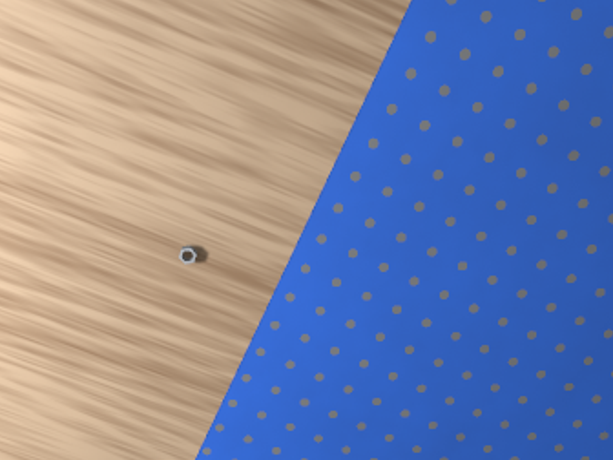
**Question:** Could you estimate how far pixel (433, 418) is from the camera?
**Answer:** about 437 millimetres

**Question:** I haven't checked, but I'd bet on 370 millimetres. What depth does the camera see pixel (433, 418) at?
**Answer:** about 437 millimetres

